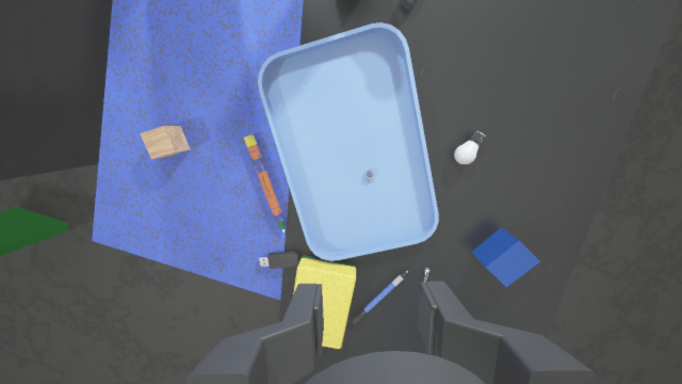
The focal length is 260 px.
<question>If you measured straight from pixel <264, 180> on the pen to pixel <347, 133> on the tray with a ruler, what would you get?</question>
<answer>10.8cm.</answer>
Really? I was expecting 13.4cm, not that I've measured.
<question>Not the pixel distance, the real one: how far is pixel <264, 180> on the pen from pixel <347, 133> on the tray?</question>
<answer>10.8cm.</answer>
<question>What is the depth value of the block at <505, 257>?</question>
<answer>28.3cm.</answer>
